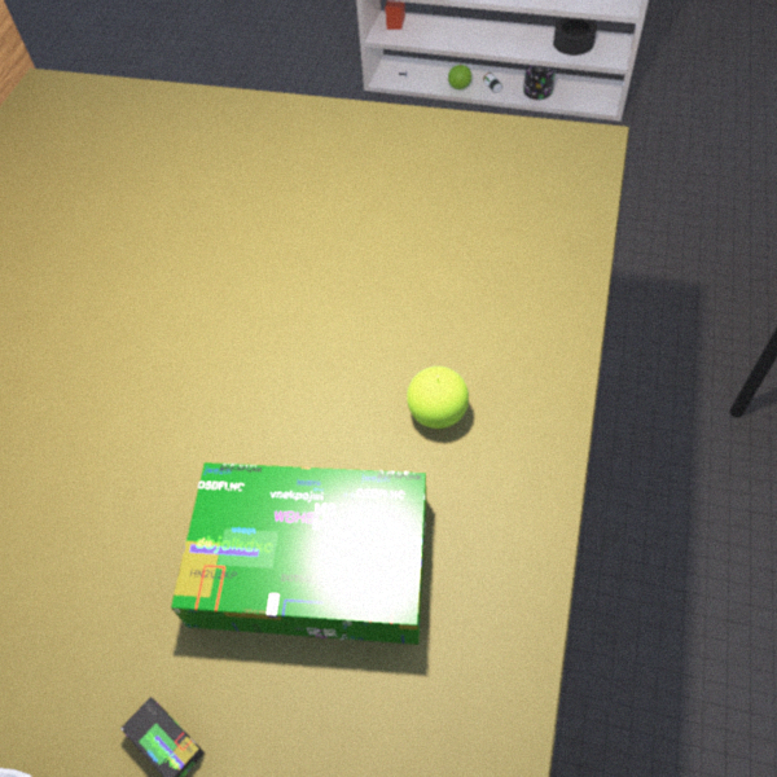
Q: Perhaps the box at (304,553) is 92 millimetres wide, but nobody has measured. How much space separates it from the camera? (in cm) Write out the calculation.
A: Actual size ≈ 16.4 cm
Endpoints: (294, 635), (305, 468)
Size in the image = sqrt((305 - 294)^2 + (635 - 468)^2) = 167 px
Focal length ≈ 800 px
Depth = focal length * actual size / size in the image = 800 * 16.4 / 167 = 78.6 cm
